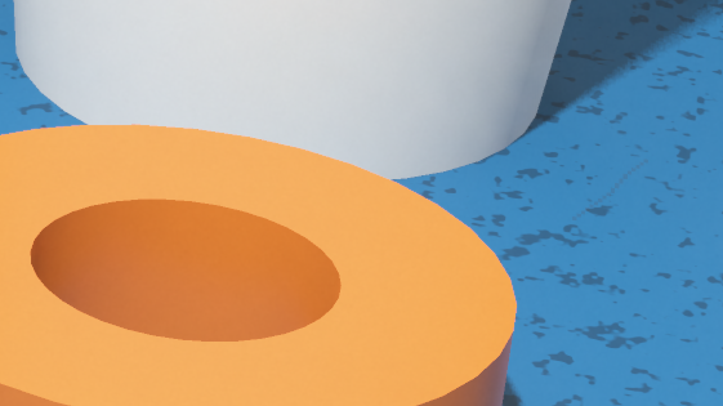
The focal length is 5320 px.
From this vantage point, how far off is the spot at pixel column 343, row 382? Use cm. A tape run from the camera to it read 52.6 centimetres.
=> 52.6 centimetres
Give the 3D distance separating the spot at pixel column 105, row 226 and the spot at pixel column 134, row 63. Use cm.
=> about 5.5 centimetres
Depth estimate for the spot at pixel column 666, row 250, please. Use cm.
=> about 60.7 centimetres
